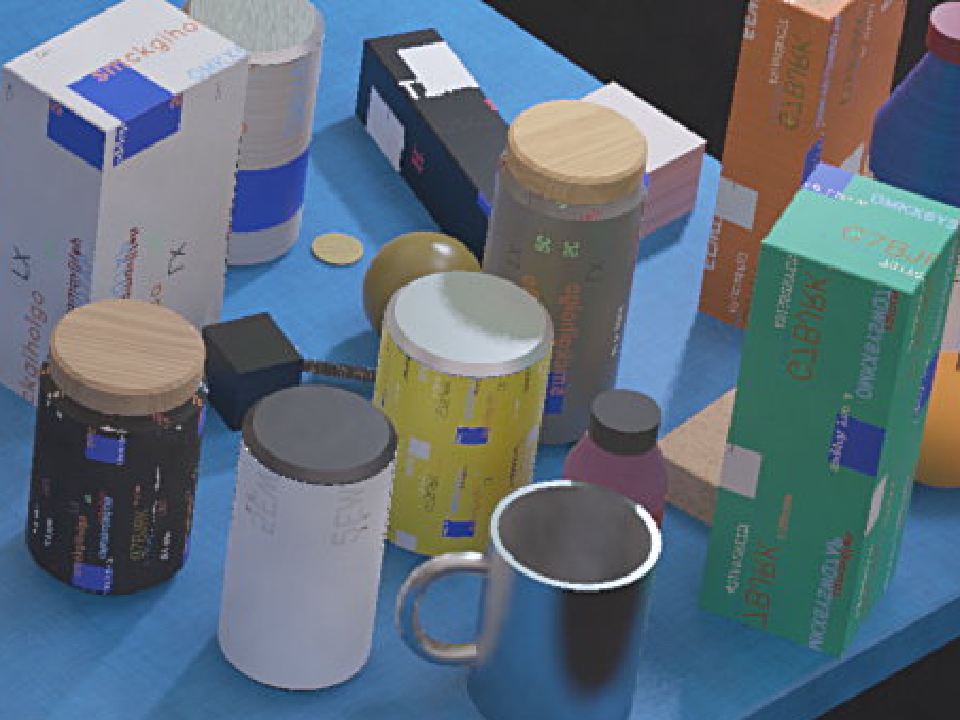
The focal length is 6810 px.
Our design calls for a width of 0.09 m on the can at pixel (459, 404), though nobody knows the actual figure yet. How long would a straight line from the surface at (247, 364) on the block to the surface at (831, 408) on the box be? 0.29 m
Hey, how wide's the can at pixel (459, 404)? 0.07 m
